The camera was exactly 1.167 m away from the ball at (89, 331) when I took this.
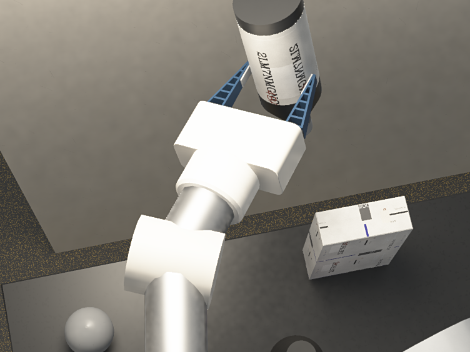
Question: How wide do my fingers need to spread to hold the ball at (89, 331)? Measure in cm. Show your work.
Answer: Distance from the camera ≈ 116.7 cm (as stated)
Endpoints: (71, 348), (106, 314)
Span in pixels = sqrt((106 - 71)^2 + (348 - 314)^2) = 49 px
Focal length ≈ 1080 px
Actual span = distance from the camera * span in pixels / focal length = 116.7 * 49 / 1080 = 5.3 cm
